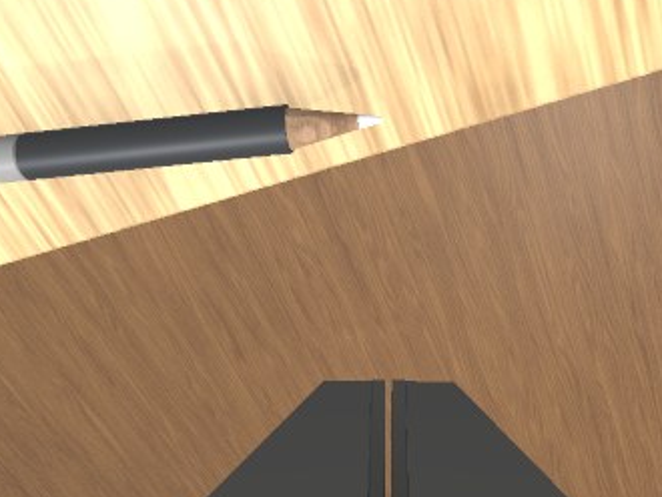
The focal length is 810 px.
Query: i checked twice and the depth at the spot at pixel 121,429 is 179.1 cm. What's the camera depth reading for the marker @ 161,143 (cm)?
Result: 29 cm
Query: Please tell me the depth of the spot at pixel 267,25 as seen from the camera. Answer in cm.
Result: 27.8 cm
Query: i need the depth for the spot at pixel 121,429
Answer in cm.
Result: 179.1 cm
